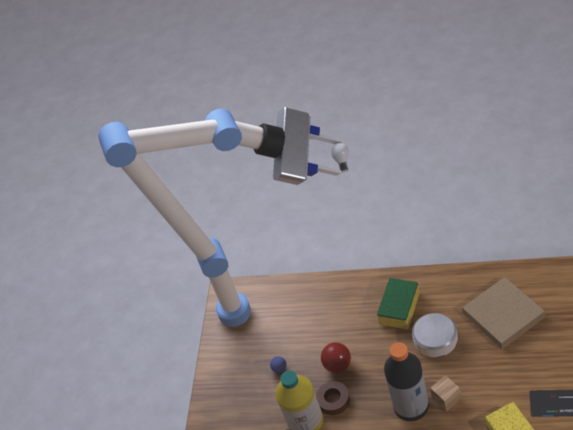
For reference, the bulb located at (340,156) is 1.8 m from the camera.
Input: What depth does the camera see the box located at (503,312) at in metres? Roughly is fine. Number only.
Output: 1.9
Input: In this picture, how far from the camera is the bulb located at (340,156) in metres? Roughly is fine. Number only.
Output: 1.8
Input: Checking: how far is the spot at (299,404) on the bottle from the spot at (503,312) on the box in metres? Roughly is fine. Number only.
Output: 0.4
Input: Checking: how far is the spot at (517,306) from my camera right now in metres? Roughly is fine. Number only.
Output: 1.9
